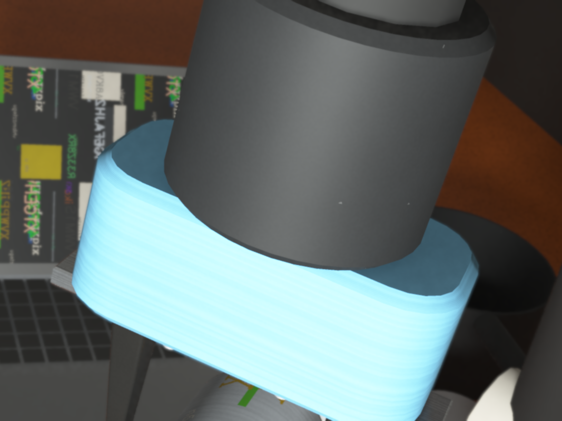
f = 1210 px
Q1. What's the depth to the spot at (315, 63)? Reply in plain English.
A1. Approximately 27.1 cm.

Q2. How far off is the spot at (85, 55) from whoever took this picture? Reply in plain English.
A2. 147.1 cm or so.

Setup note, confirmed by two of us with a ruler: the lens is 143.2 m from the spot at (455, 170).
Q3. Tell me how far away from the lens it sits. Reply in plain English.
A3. That 143.2 m doesn't fit this picture. I'd estimate 143.2 cm.

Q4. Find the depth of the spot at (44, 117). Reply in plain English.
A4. 103.7 cm from the camera.

